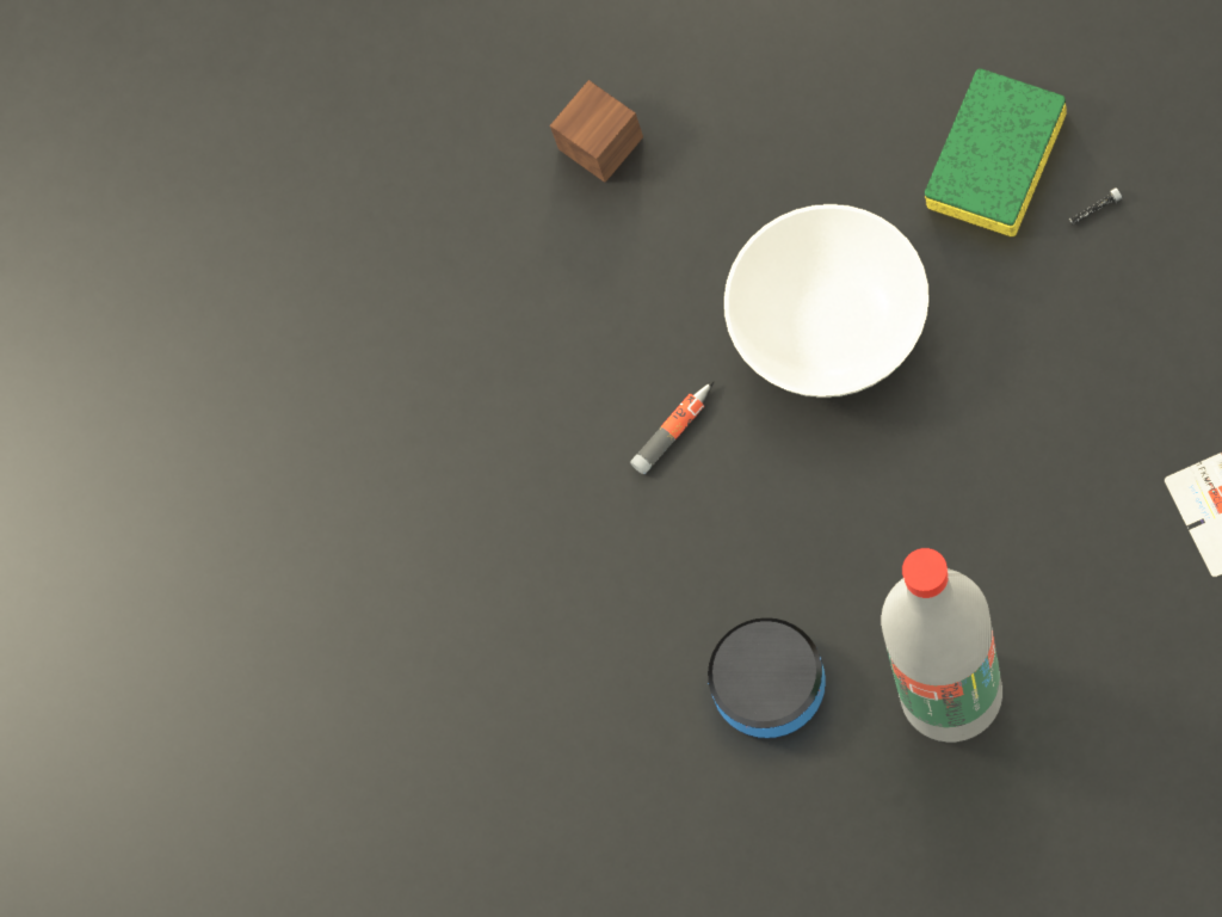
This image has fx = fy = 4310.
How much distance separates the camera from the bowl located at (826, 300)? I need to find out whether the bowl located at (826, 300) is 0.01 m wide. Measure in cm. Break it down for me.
Actual span: about 15.1 cm
Opposite edges: (755, 370), (896, 229)
Span in the image = sqrt((896 - 755)^2 + (370 - 229)^2) = 199 px
Distance = focal length * actual span / span in the image = 4310 * 15.1 / 199 = 327.0 cm
